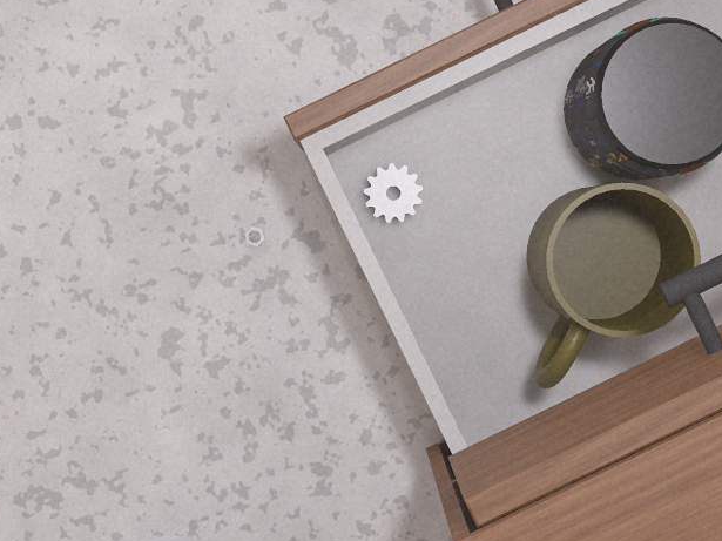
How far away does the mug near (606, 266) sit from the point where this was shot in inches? 38.8 inches
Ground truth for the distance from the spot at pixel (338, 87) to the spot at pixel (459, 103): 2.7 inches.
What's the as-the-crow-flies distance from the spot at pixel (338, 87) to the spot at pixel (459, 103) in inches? 2.7 inches
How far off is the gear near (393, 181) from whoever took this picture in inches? 40.2 inches
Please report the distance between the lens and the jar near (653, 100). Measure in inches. 35.8 inches
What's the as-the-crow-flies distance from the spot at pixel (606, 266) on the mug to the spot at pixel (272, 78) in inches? 8.4 inches
